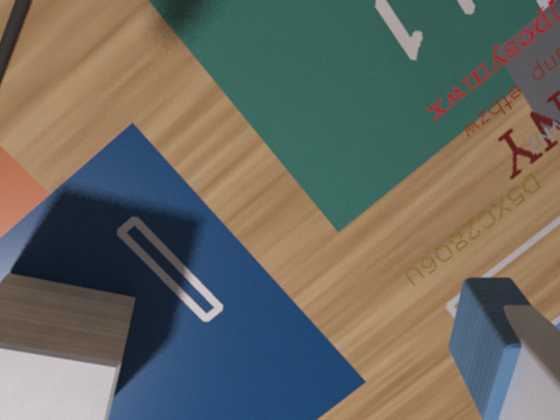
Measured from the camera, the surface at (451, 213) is 0.215 metres away.
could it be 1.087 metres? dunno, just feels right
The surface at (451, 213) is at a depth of 0.215 metres.
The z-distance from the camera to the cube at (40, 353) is 0.148 metres.
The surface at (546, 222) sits 0.224 metres from the camera.
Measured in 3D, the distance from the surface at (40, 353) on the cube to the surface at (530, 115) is 0.201 metres.
